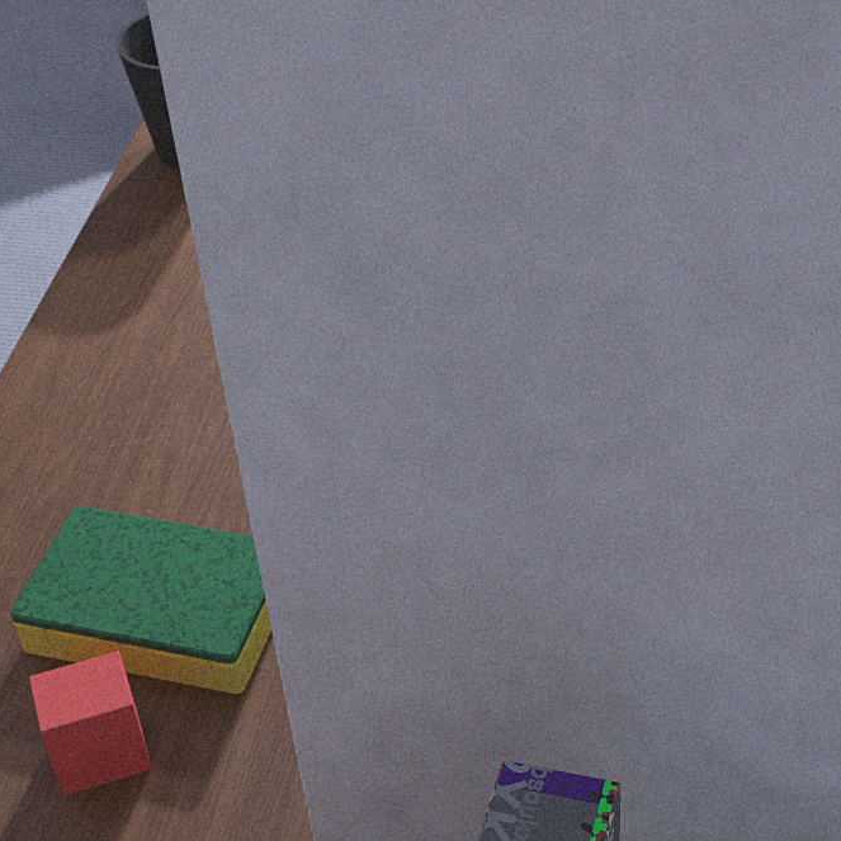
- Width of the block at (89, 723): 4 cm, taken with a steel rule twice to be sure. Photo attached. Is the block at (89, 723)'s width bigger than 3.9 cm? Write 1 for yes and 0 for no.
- 1
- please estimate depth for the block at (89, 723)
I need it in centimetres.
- 73.5 cm.
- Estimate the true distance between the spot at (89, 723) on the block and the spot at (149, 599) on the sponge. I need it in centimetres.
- Straight line: 8.3 cm.
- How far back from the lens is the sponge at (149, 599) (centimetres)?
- It's 80.3 cm away.
